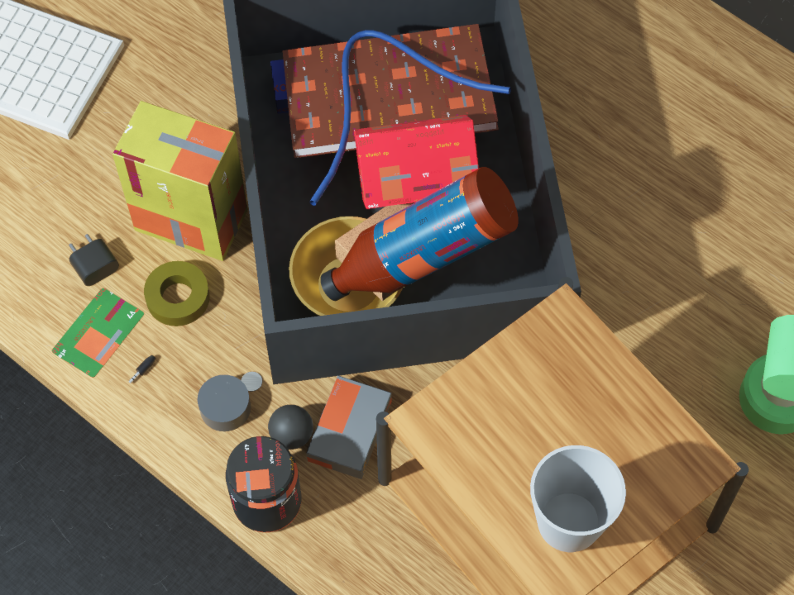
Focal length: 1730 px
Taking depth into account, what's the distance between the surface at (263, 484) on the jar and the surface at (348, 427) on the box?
0.4 feet
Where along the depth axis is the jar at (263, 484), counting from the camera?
5.2 feet
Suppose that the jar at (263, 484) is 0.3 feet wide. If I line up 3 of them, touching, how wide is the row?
0.9 feet
